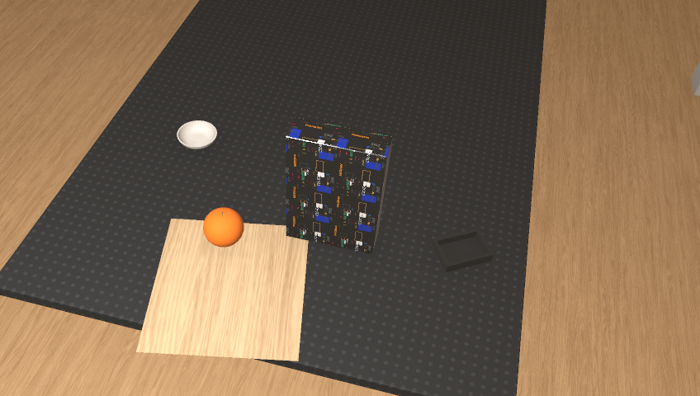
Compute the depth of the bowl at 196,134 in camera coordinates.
around 1.58 metres
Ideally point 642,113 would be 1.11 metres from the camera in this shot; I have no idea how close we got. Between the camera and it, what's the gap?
around 2.87 metres
